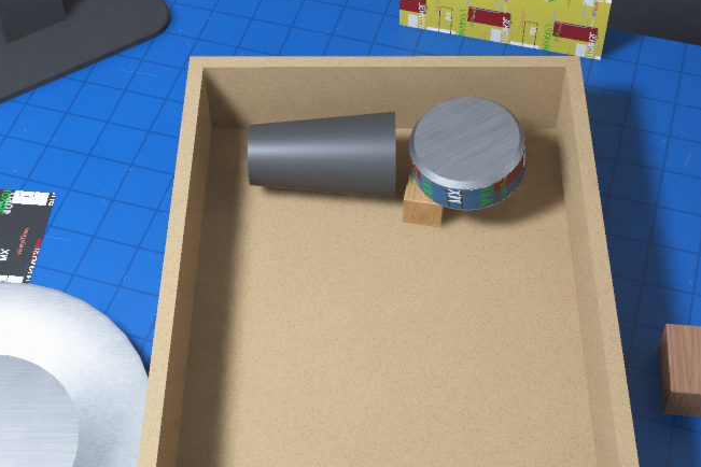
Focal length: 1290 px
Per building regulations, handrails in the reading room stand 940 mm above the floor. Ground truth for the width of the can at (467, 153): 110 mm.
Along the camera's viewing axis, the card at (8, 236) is 1312 mm out.
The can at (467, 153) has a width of 110 mm.
